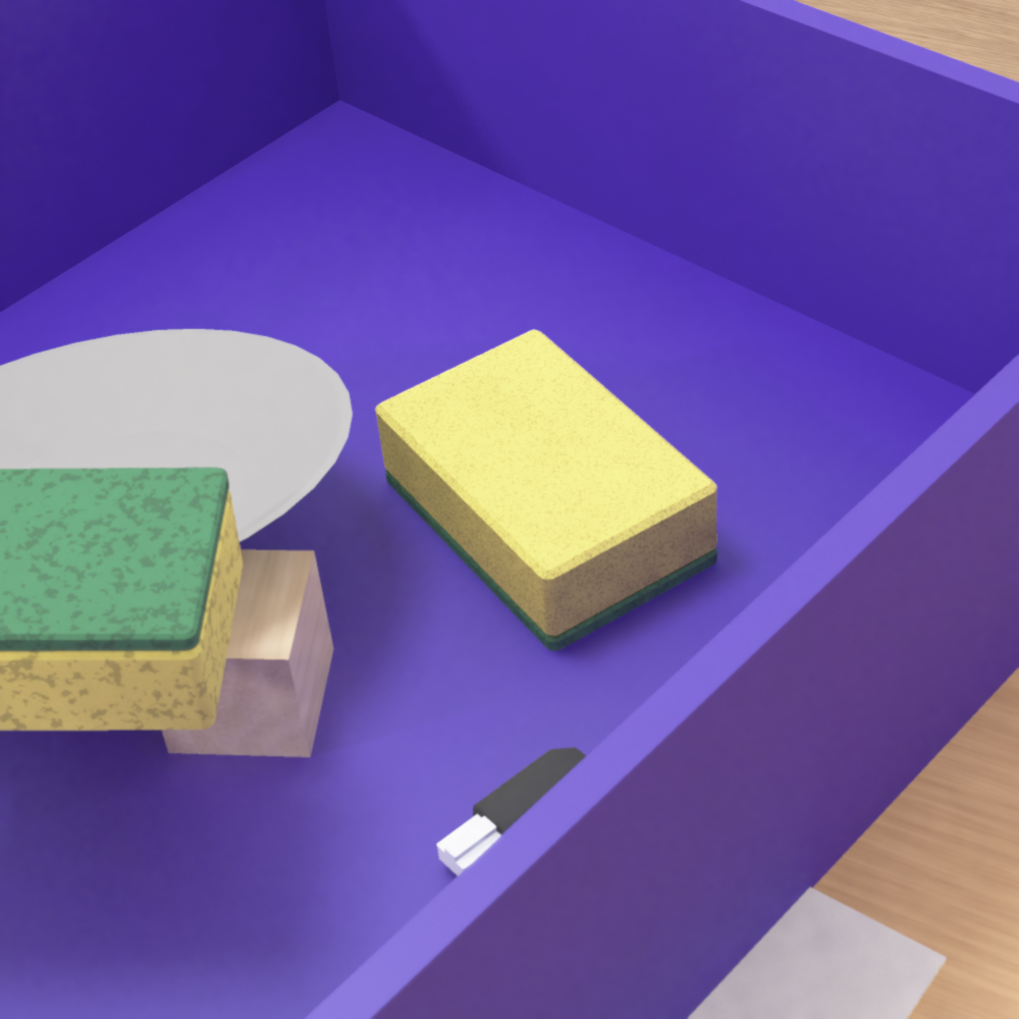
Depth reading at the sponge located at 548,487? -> Around 0.624 m.
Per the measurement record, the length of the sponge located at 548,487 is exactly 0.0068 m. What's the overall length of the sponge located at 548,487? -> I think there's been a mix-up: it looks like 0.105 m, not 0.0068 m.
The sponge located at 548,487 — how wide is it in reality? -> Maybe 0.071 m.
